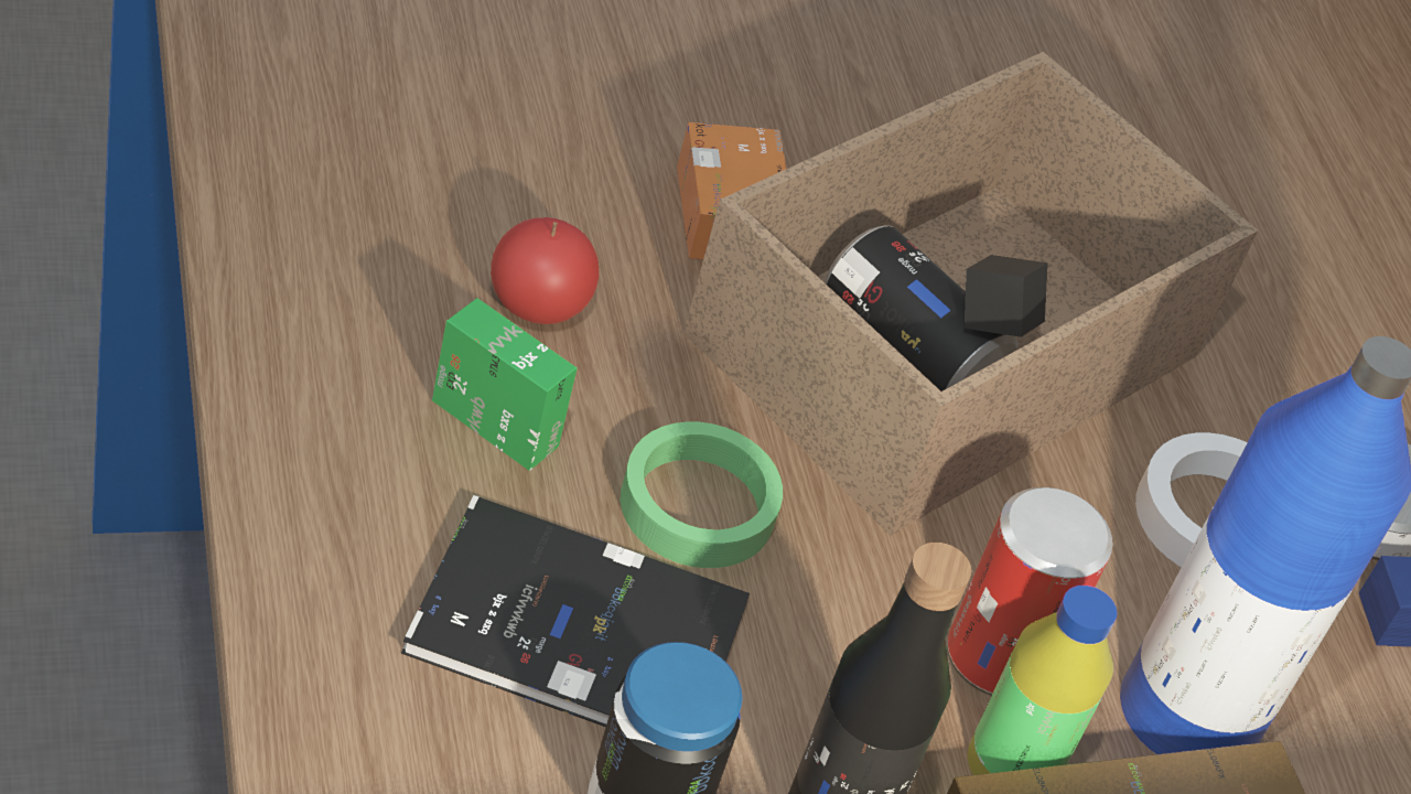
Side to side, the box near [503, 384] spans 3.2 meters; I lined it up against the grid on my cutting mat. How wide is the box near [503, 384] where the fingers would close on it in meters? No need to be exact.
Roughly 0.1 meters. The 3.2 meters figure must have the wrong number or unit.
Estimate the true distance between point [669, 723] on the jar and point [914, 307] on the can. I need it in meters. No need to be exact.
0.4 meters
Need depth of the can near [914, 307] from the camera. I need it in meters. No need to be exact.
1.6 meters
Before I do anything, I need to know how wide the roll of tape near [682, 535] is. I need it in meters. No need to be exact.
0.1 meters
